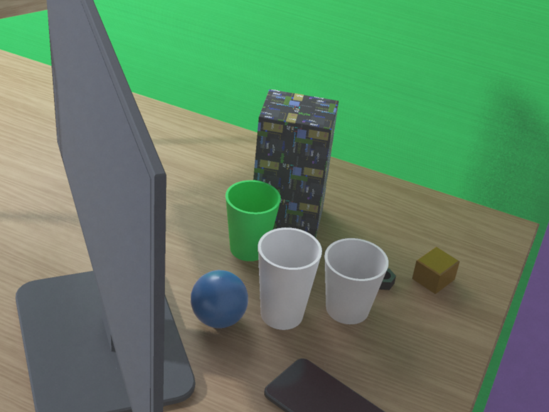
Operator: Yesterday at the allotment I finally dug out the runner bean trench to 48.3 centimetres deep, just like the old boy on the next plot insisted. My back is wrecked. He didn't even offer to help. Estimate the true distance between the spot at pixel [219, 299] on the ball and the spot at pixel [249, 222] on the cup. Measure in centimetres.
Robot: 12.7
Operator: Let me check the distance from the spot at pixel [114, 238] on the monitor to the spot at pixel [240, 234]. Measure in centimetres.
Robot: 35.7
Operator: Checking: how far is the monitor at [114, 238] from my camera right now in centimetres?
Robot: 78.9
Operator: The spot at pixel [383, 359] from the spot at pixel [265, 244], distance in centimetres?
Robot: 18.9
